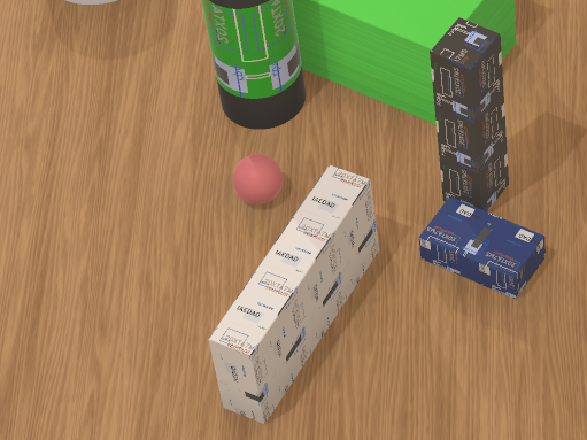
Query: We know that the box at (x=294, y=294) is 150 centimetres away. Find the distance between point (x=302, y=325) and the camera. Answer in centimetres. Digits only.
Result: 153
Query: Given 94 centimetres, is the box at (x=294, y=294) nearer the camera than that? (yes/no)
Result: no
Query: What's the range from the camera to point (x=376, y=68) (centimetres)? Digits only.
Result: 167
